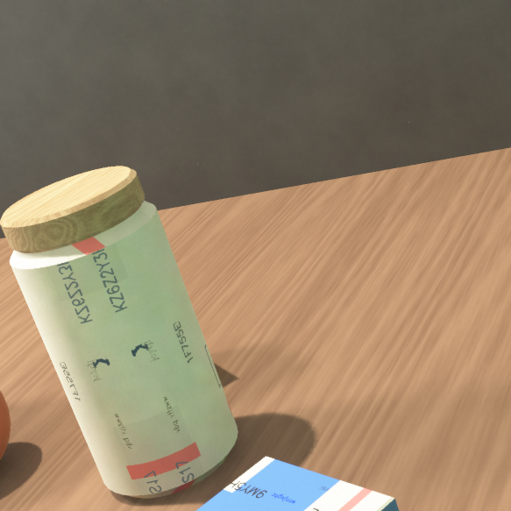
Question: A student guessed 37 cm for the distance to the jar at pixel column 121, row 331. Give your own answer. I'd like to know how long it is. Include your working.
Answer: Depth: about 47.3 cm
Opposite edges: (61, 181), (184, 488)
Apparent size = sqrt((184 - 61)^2 + (488 - 181)^2) = 331 px
Focal length: about 1050 px
True size = depth * apparent size / focal length = 47.3 * 331 / 1050 = 14.9 cm
